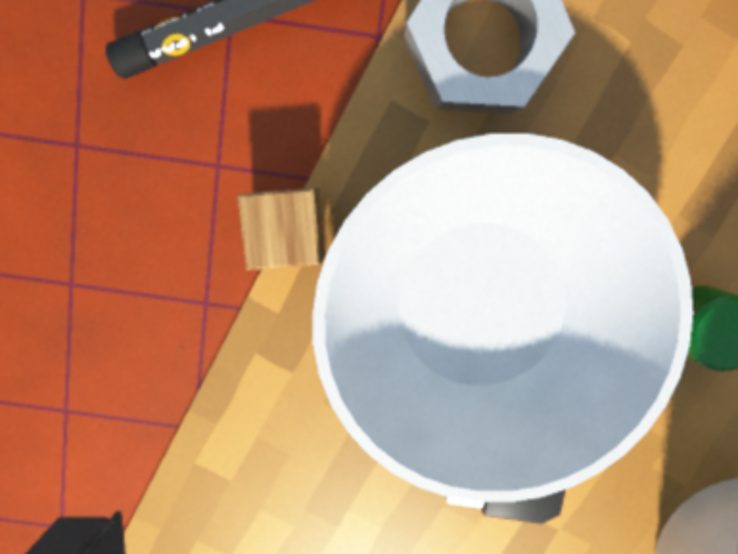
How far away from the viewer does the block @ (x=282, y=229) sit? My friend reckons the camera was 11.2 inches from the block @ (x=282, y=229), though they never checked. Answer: about 7.1 inches
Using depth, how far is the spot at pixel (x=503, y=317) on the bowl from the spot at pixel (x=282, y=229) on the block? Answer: about 2.9 inches
